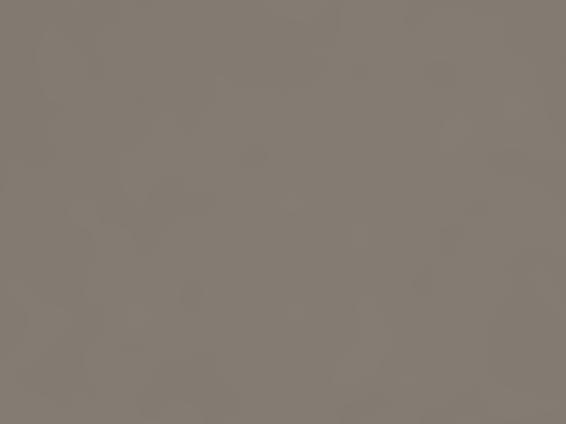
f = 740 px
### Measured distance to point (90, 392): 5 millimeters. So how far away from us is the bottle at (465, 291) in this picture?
Roughly 4 millimeters.

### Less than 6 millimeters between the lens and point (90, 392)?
Yes.

